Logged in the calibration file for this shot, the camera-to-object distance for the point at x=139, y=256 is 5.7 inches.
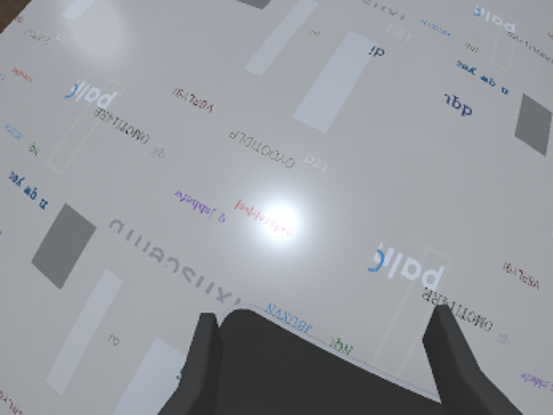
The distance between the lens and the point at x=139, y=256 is 5.7 inches.
